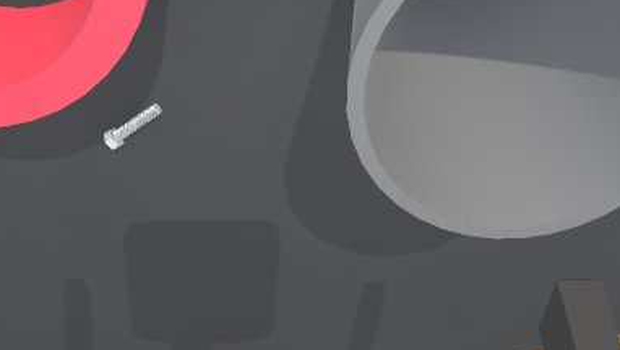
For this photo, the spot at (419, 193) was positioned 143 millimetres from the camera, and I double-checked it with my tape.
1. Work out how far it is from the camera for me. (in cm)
14.3 centimeters
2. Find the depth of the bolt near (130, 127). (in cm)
23.4 centimeters
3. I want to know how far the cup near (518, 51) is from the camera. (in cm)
18.2 centimeters
